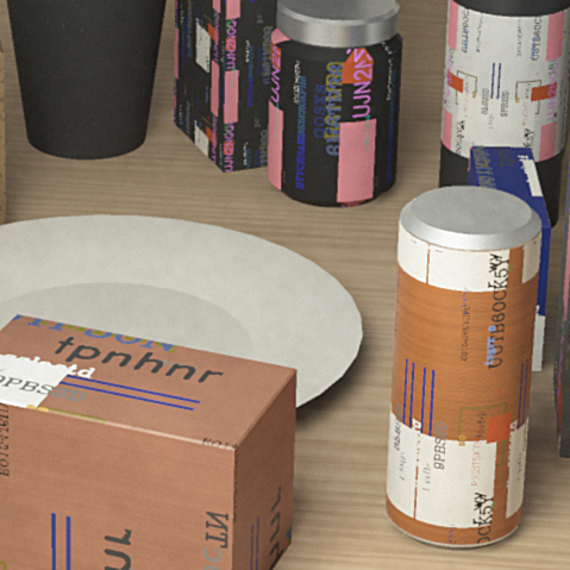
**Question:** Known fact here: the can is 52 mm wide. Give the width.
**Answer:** 52 mm

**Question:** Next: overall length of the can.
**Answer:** 140 mm

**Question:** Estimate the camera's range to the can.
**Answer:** 986 mm

